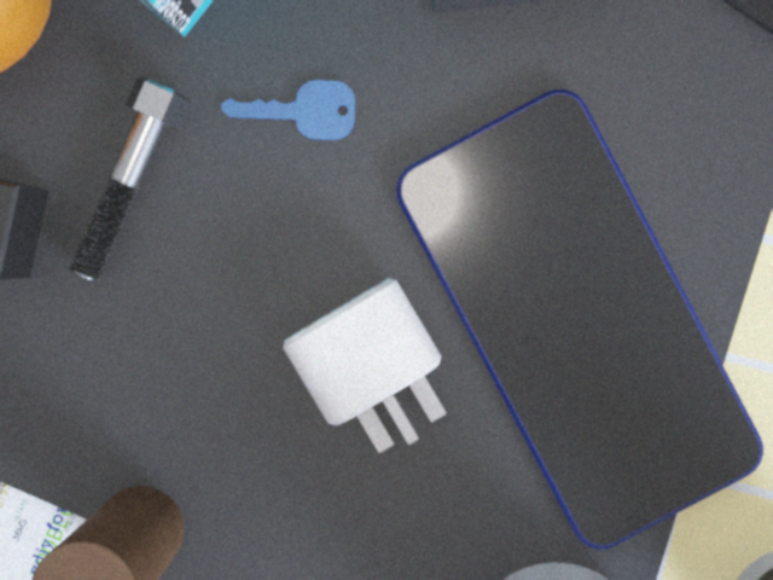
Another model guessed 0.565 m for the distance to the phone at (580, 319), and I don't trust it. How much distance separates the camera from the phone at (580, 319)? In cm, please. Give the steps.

Actual span ≈ 15.7 cm
Edge pixels: (478, 128), (682, 510)
Apparent span = √((682 - 478)² + (510 - 128)²) = 433 px
Focal length ≈ 1200 px
Distance from the camera = focal length × actual span / apparent span = 1200 × 15.7 / 433 = 43.5 cm
